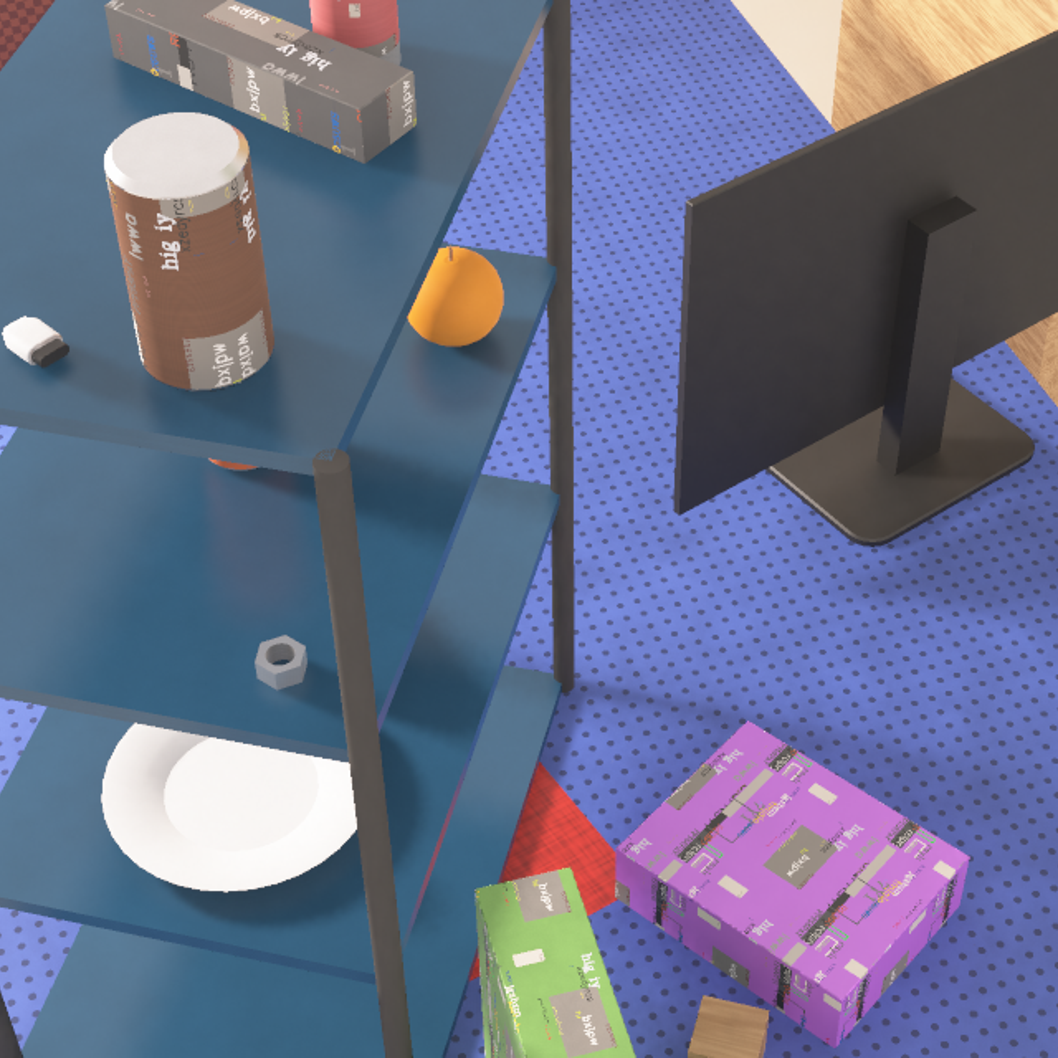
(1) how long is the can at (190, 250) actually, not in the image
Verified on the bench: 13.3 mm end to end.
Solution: That 13.3 mm doesn't fit this picture. I'd estimate 13.3 cm.
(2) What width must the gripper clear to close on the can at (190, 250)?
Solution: Approximately 6.4 cm.
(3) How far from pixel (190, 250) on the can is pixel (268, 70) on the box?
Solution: Straight line: 23.8 cm.
